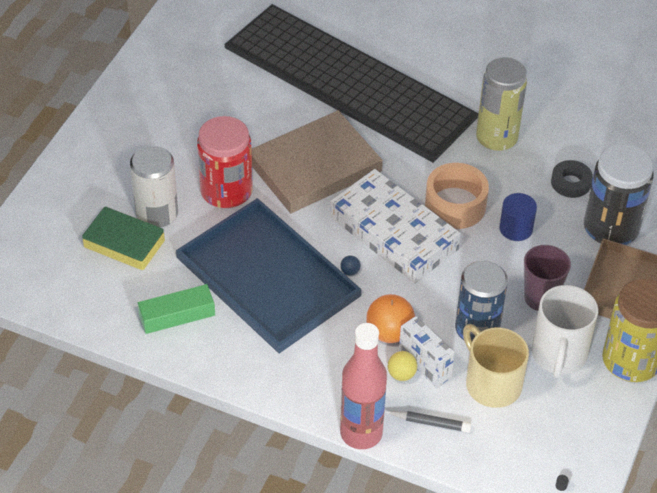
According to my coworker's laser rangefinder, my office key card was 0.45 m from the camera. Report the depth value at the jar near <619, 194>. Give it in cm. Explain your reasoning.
Actual size ≈ 15.0 cm
Edge pixels: (607, 239), (631, 145)
Size in the image = √((631 − 607)² + (239 − 145)²) = 97 px
Focal length ≈ 1590 px
Depth = focal length × actual size / size in the image = 1590 × 15.0 / 97 = 245.9 cm
